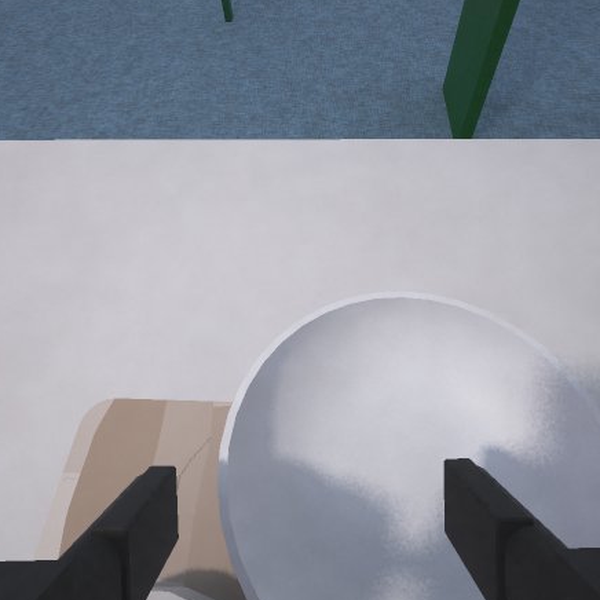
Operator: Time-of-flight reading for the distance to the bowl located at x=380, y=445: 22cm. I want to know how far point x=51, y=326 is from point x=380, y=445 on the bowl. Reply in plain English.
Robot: It comes to 24.2cm.
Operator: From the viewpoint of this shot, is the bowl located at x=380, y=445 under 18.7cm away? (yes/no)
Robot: no
